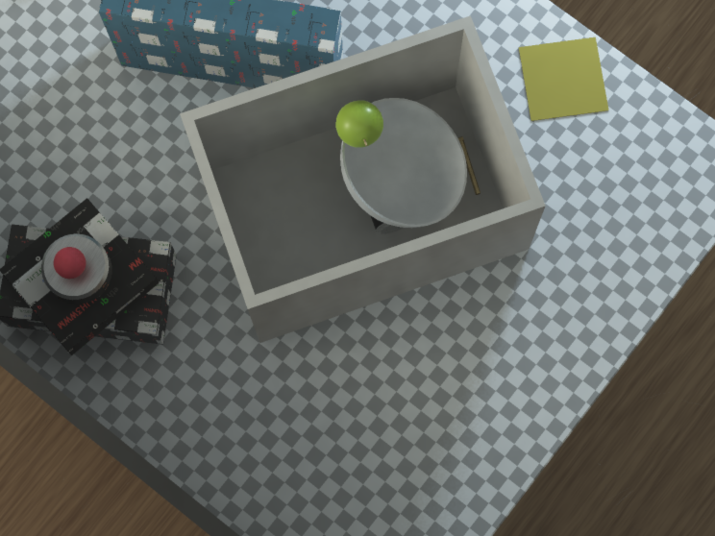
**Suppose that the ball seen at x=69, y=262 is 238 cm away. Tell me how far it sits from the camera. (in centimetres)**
238 cm

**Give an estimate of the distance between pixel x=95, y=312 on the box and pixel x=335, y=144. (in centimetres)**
47 cm

